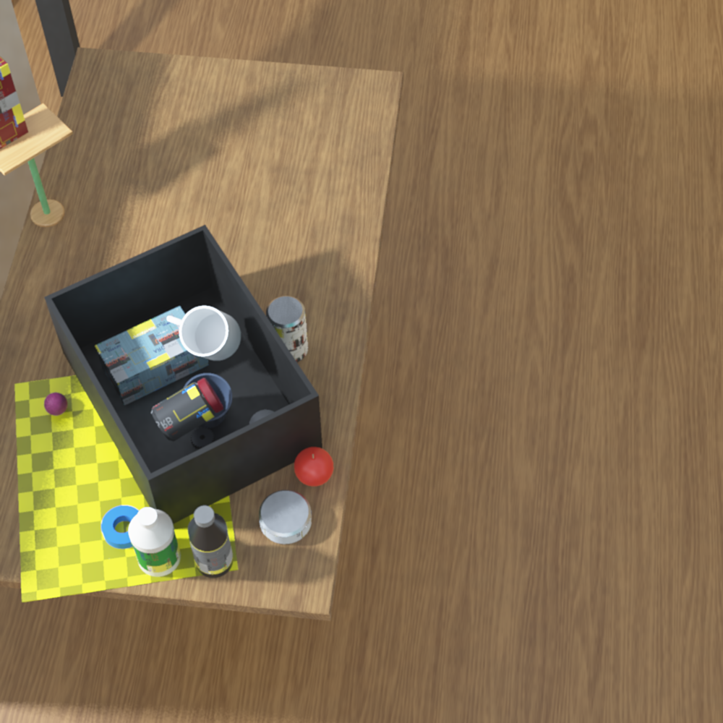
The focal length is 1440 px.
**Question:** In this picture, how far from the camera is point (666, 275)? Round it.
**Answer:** About 336 cm from the camera.

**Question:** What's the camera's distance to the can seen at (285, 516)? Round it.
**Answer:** I'd estimate 233 cm.

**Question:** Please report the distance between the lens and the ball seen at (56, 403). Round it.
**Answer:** 244 cm or so.

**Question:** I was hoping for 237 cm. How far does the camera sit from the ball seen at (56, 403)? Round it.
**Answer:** It's roughly 244 cm from the lens.

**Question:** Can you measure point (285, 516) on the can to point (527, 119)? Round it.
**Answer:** My estimate is 165 cm.

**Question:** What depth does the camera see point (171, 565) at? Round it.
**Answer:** About 230 cm from the camera.

